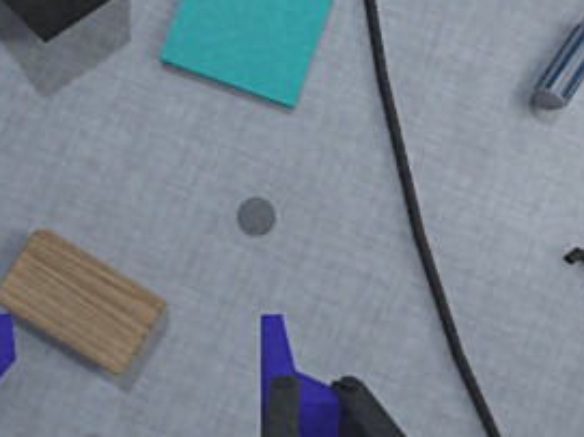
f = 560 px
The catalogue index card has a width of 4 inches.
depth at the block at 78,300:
10 inches.
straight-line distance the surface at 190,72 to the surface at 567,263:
9 inches.
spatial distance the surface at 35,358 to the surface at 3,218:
3 inches.
